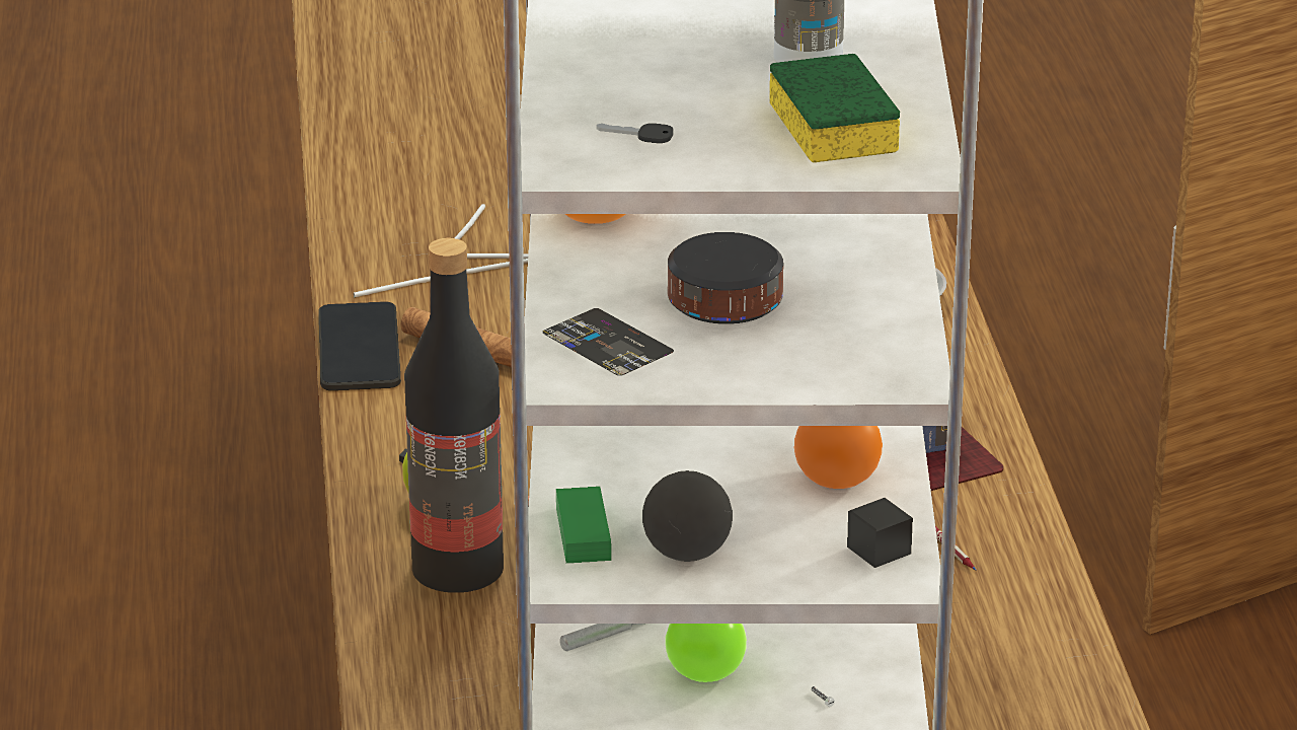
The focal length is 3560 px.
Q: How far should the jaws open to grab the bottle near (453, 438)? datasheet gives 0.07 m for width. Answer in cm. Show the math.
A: Actual size = 7.0 cm (from the question)
So the width is 7.0 cm.
